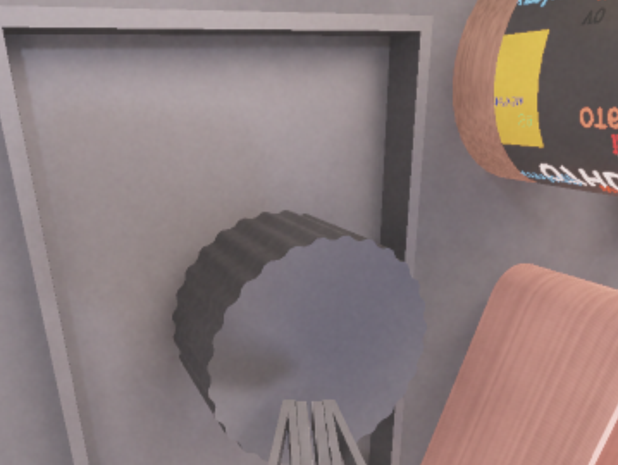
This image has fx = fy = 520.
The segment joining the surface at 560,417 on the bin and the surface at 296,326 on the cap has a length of 9.2 cm.
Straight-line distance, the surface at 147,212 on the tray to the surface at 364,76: 6.3 cm.
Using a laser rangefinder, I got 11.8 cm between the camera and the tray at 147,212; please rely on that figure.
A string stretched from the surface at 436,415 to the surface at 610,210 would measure 9.7 cm.
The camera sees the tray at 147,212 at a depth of 11.8 cm.
